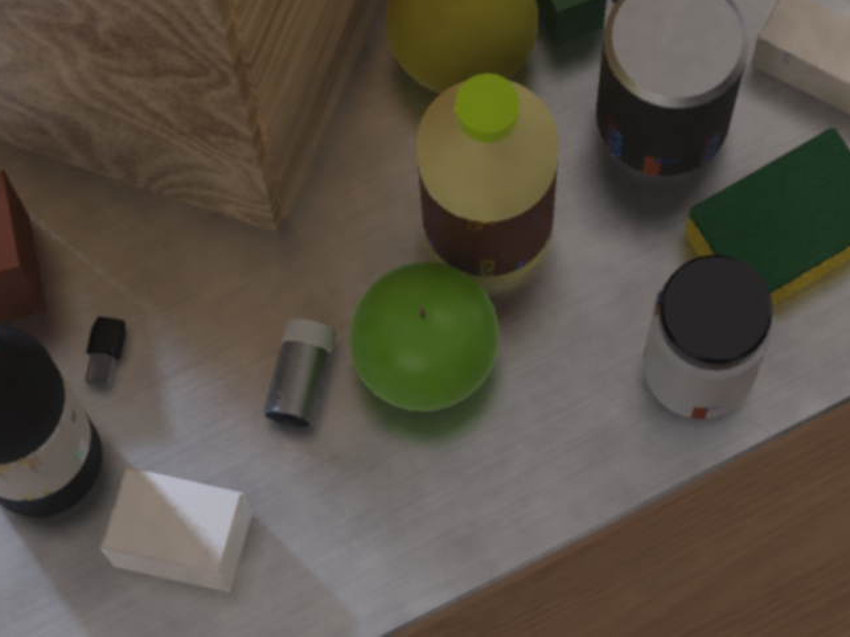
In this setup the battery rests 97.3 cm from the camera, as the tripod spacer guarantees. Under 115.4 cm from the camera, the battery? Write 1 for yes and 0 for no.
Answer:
1
